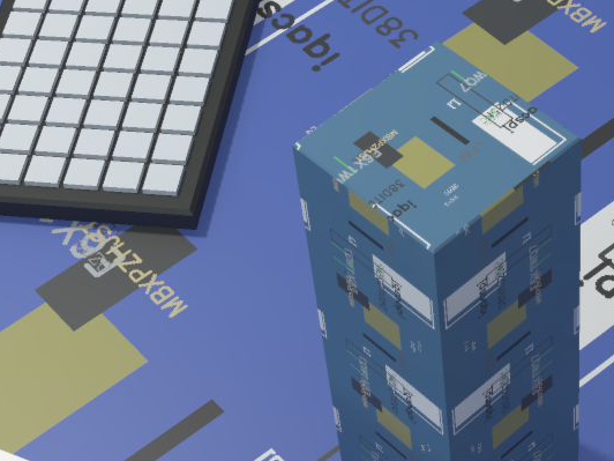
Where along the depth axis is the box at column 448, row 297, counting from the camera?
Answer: 0.64 m.
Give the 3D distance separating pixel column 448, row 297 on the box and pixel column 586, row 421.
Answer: 0.193 m.
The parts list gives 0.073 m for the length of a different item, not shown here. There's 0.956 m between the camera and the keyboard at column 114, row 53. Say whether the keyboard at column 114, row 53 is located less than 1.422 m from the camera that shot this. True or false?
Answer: True.
